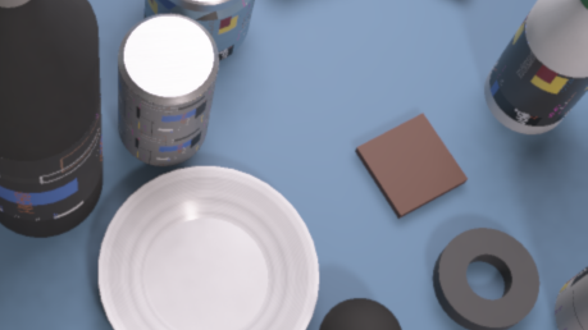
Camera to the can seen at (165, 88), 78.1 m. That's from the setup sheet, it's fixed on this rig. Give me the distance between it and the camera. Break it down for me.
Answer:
78.1 m can't be right, so I'll go by the picture.
Physical size ≈ 6.3 cm
Opposite edges: (118, 90), (213, 90)
Apparent size = 213 - 118 = 95 px
Focal length ≈ 1200 px
Depth = focal length * physical size / apparent size = 1200 * 6.3 / 95 = 79.6 cm
